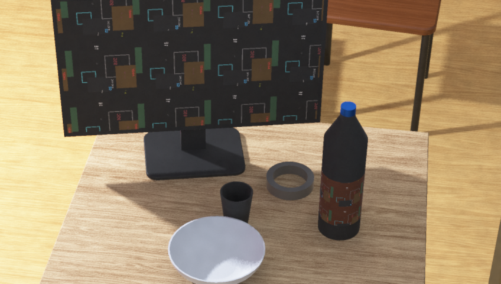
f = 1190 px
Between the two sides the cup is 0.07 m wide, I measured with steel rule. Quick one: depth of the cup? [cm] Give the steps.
Actual span: about 7.0 cm (from the question)
Edges: (221, 198), (250, 203)
Span in the image = sqrt((250 - 221)^2 + (203 - 198)^2) = 29 px
Depth = focal length * actual span / span in the image = 1190 * 7.0 / 29 = 287.2 cm
